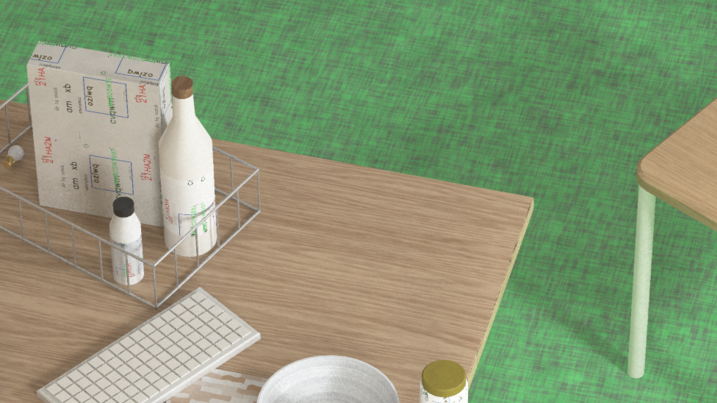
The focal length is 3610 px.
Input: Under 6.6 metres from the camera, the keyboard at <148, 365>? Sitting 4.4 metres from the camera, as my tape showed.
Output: Yep
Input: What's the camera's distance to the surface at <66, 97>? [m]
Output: That's 4.5 metres.
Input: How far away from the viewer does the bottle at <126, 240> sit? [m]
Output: 4.5 metres.
